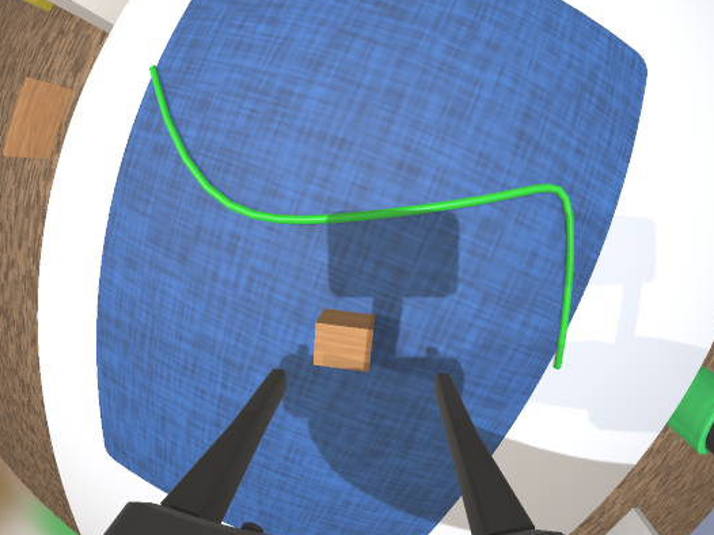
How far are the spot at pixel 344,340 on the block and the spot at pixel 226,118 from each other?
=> ~15.2 cm
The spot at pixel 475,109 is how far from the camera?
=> ~16.9 cm
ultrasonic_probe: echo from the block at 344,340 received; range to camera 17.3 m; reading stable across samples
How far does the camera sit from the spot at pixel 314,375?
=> ~20.7 cm
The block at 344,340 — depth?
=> About 17.3 cm, going by the photo. Is 17.3 m a typo?
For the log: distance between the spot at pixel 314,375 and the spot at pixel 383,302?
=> ~6.8 cm
